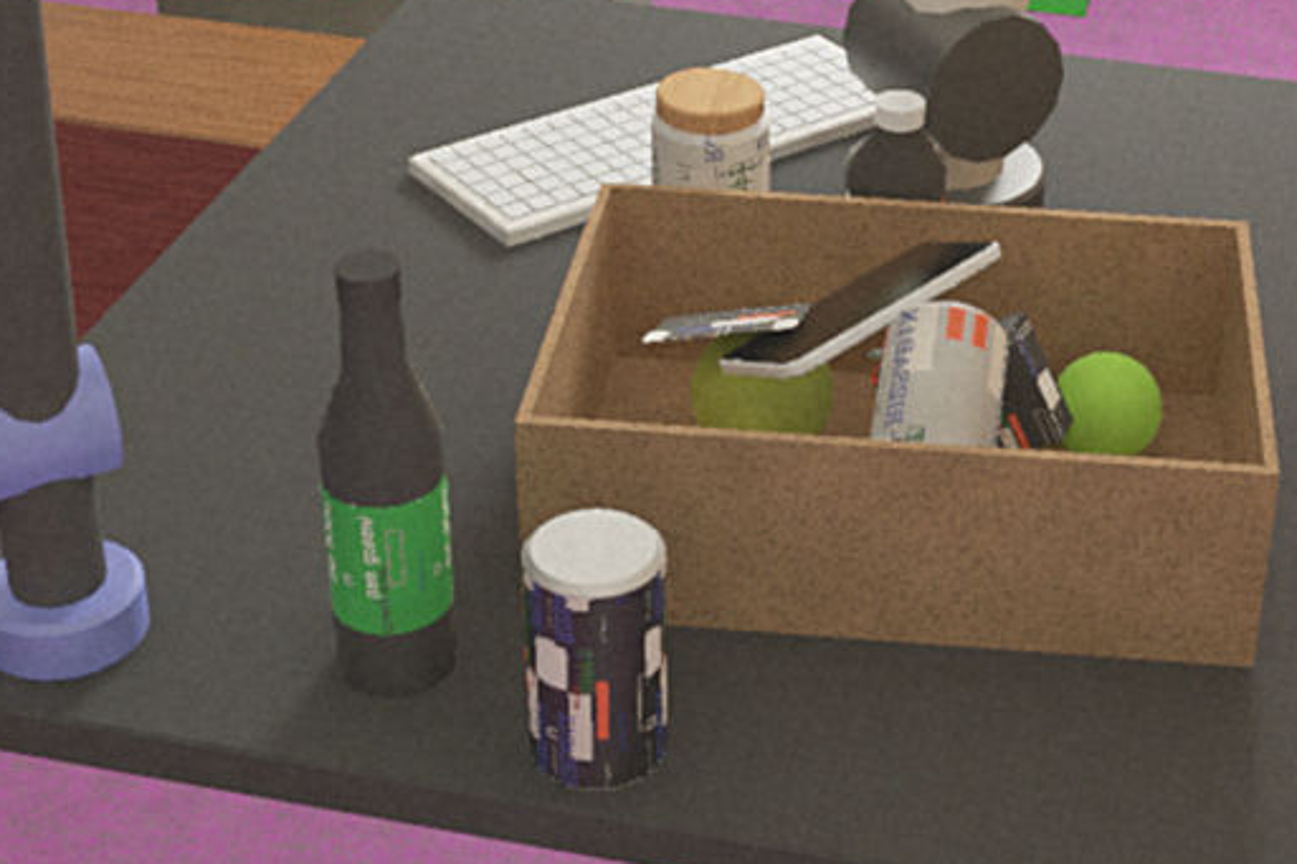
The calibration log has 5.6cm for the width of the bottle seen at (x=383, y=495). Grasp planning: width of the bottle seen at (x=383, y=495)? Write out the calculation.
Real size ≈ 5.6 cm (given)
Answer: 5.6 cm
